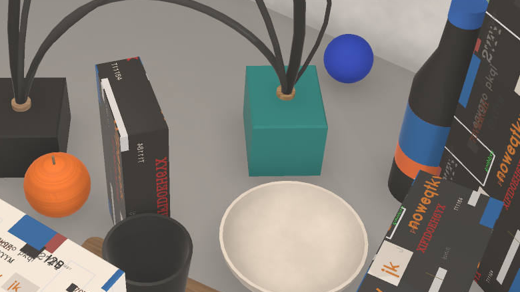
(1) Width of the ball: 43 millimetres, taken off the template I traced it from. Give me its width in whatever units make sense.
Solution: 43 millimetres
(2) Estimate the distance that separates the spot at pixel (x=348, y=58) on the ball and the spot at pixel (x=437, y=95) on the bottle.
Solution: roughly 159 millimetres
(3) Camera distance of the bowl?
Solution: roughly 618 millimetres
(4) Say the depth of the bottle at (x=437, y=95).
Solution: roughly 574 millimetres
